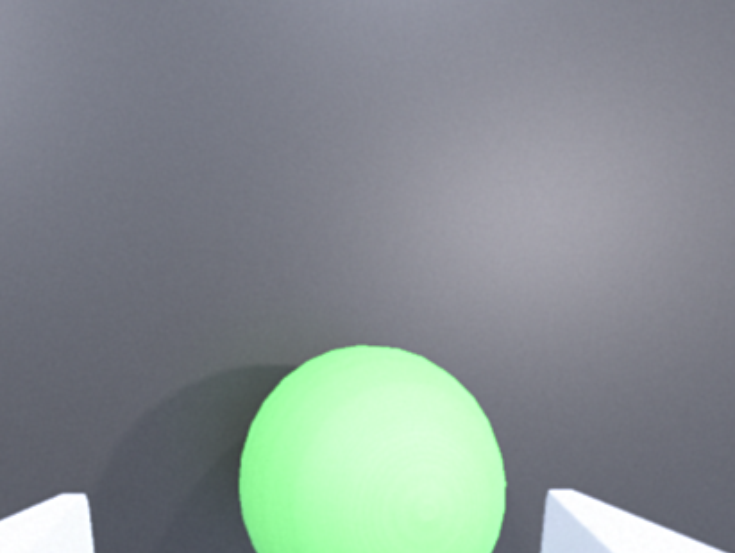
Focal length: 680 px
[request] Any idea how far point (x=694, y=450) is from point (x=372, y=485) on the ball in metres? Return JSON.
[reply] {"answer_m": 0.163}
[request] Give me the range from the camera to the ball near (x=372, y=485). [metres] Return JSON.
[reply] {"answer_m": 0.147}
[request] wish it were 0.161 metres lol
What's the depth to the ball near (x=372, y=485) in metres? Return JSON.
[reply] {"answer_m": 0.147}
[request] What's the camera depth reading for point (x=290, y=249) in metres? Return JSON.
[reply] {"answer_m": 0.209}
